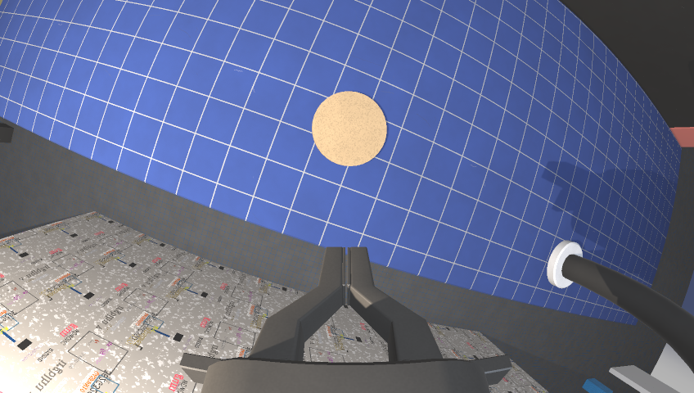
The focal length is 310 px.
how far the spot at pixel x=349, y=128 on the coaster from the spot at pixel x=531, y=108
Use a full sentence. The vector from the spot at pixel x=349, y=128 on the coaster to the spot at pixel x=531, y=108 has a length of 31 centimetres.
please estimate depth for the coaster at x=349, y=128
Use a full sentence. The camera is separated from the coaster at x=349, y=128 by 38.3 centimetres.
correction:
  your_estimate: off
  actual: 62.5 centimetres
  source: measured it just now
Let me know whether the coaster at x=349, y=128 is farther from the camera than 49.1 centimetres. yep
